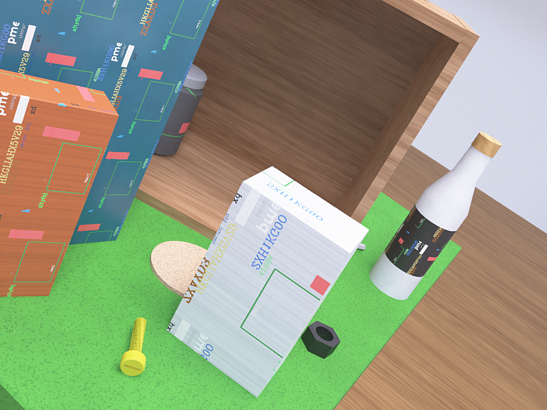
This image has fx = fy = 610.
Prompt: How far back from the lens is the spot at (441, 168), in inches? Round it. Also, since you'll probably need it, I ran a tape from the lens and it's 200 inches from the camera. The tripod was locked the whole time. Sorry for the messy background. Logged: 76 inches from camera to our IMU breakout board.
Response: 200 inches from the camera.

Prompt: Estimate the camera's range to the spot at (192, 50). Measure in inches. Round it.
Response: The camera is 21 inches from the spot at (192, 50).

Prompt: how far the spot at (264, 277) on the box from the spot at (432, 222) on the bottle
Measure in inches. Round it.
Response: It comes to 13 inches.

